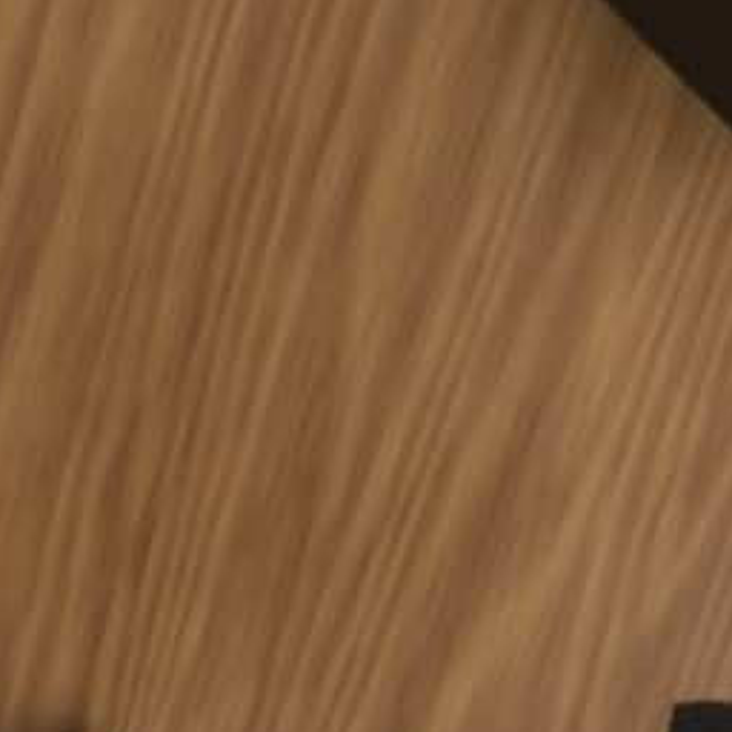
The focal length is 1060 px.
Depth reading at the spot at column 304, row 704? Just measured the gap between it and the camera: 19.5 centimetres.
19.5 centimetres
